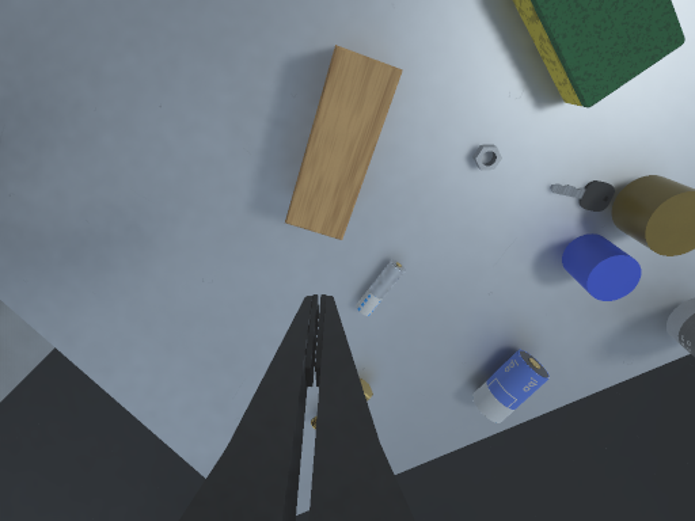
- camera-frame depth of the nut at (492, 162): 30 centimeters.
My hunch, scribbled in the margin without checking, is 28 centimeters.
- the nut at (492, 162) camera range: 30 centimeters.
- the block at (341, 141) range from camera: 25 centimeters.
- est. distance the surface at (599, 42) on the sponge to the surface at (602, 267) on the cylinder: 15 centimeters.
